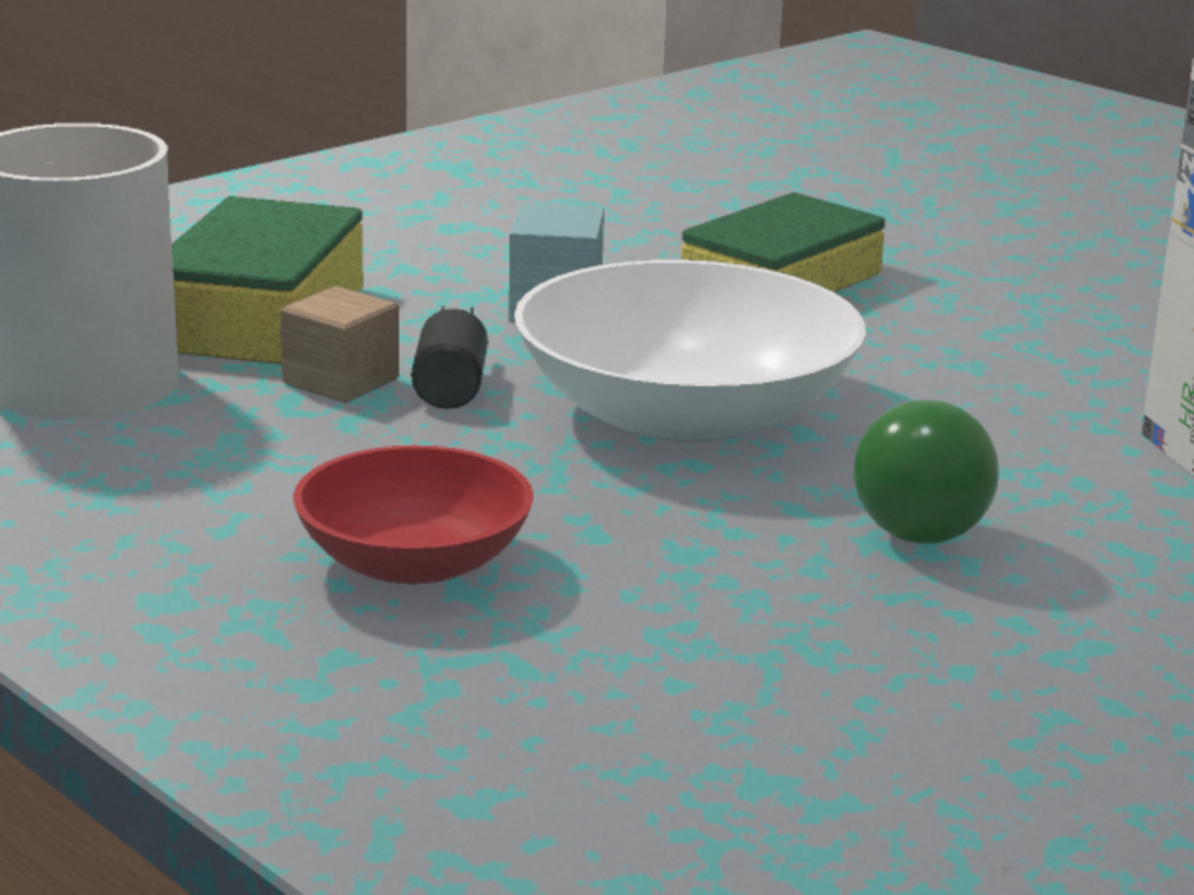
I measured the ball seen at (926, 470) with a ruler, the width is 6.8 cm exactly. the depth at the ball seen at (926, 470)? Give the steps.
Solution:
Physical size = 6.8 cm (from the question)
Endpoints: (855, 471), (999, 471)
Size in the image = 999 - 855 = 144 px
Focal length ~ 2240 px
Depth = focal length * physical size / size in the image = 2240 * 6.8 / 144 = 105.8 cm
